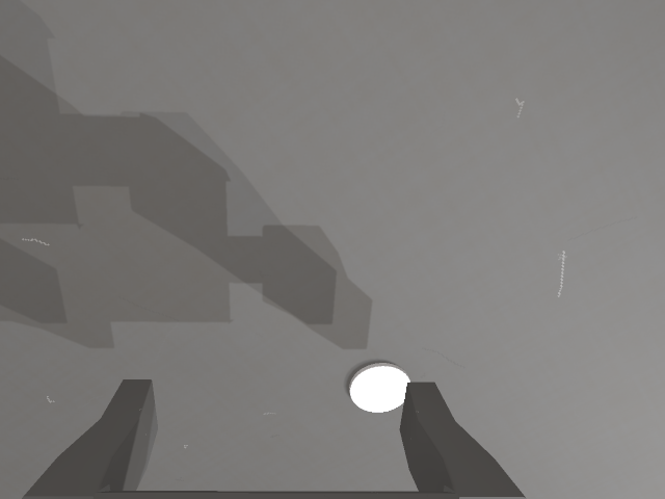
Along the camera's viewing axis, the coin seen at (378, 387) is 20 centimeters out.
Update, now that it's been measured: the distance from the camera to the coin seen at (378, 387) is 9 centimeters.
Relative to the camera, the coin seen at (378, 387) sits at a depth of 9 centimeters.
